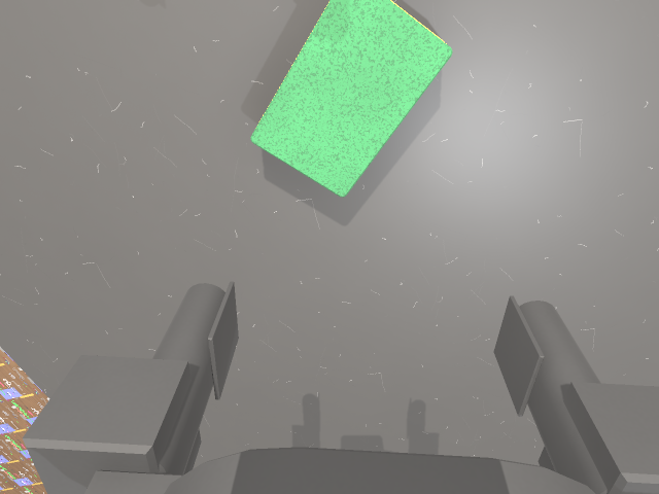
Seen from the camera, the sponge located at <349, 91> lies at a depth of 27 cm.
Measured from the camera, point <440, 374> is 44 cm away.
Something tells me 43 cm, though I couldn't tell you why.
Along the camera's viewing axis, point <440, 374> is 44 cm out.
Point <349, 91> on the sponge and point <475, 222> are 15 cm apart.
